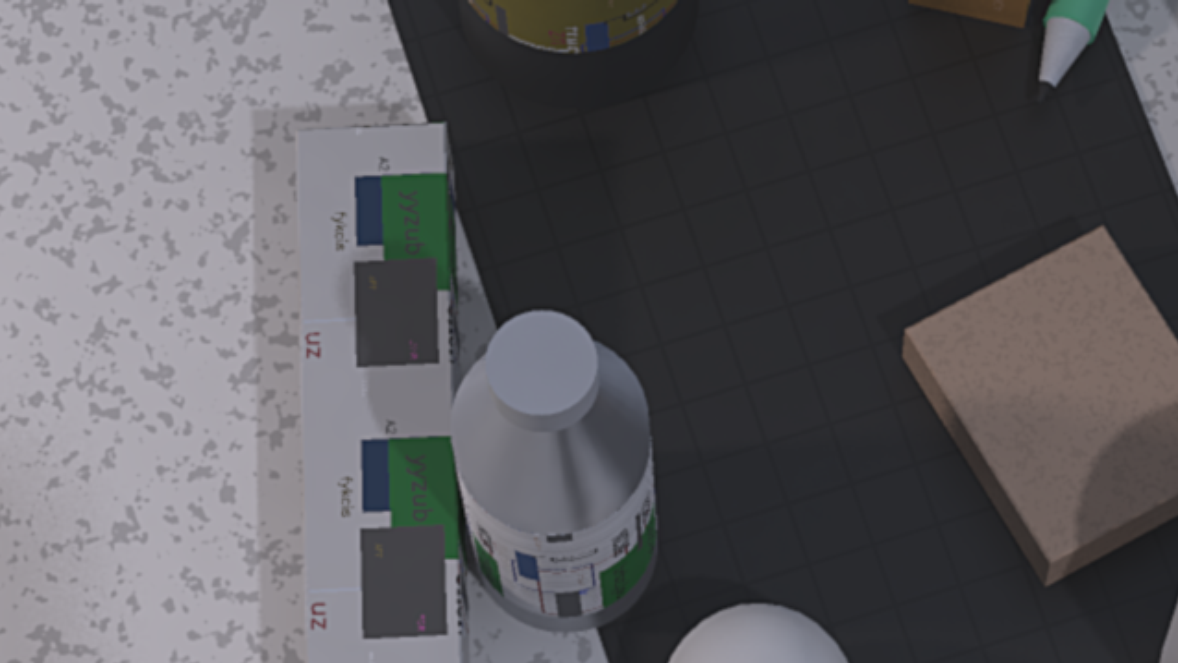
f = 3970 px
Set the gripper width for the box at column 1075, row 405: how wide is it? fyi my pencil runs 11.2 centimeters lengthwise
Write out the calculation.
Distance from the camera ≈ 119.4 cm
Edges: (971, 467), (1176, 340)
Size in pixels = √((1176 - 971)² + (467 - 340)²) = 241 px
Physical size = distance from the camera · size in pixels / focal length = 119.4 · 241 / 3970 = 7.2 cm
